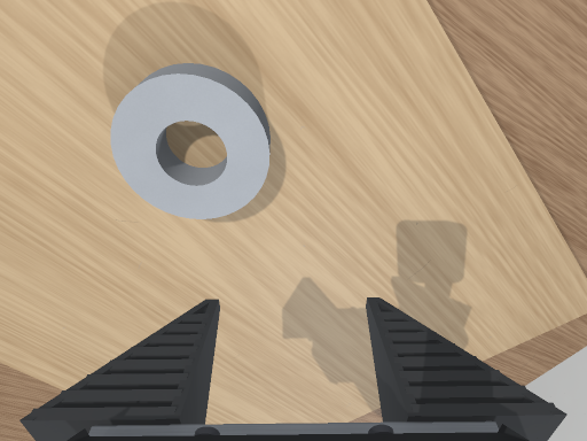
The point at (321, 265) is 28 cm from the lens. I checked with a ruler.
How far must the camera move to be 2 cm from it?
26 cm
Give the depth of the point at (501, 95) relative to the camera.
around 22 cm
